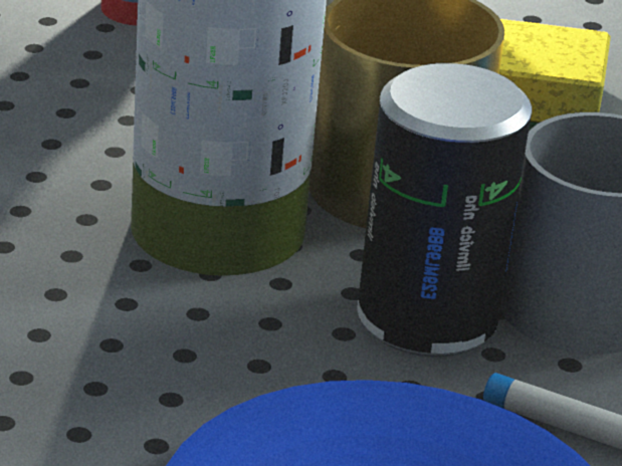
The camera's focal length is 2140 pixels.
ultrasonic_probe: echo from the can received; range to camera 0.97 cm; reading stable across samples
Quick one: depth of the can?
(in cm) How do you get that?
0.97 cm can't be right, so I'll go by the picture.
Real size ≈ 13.4 cm
Endpoints: (427, 356), (460, 65)
Apparent size = sqrt((460 - 427)^2 + (356 - 65)^2) = 293 px
Distance from the camera = focal length * real size / apparent size = 2140 * 13.4 / 293 = 97.9 cm
